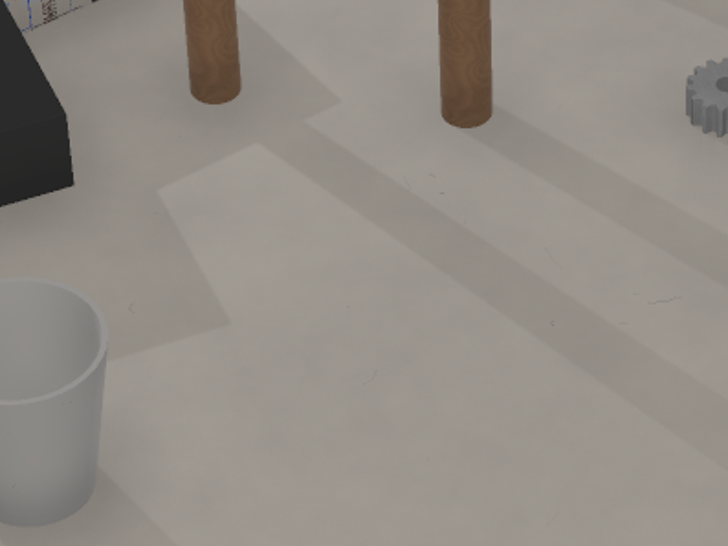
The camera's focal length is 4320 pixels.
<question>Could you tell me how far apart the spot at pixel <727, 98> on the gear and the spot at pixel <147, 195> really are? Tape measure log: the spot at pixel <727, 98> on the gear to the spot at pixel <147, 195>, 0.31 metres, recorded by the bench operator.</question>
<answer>0.31 metres</answer>
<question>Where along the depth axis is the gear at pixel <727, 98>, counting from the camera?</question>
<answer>2.28 metres</answer>
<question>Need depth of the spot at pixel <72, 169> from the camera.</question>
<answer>2.27 metres</answer>
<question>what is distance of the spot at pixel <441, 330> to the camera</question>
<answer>2.19 metres</answer>
